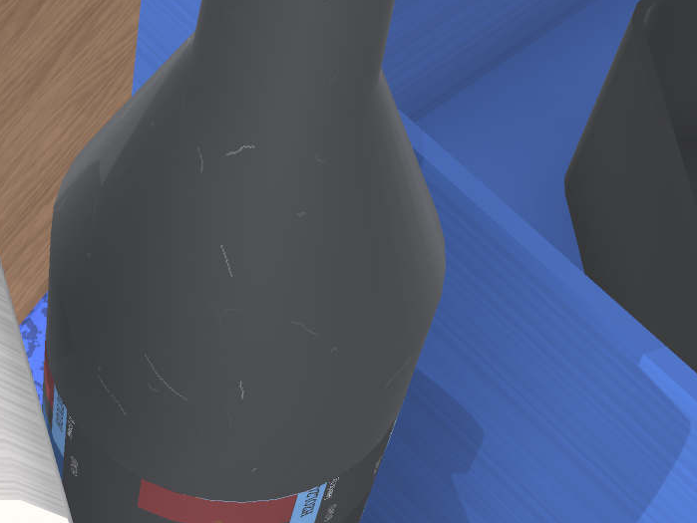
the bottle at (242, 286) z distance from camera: 31.5 cm
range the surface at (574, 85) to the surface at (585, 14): 3.5 cm
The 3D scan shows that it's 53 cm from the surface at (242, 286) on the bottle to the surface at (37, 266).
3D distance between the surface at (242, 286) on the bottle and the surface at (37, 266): 53 cm
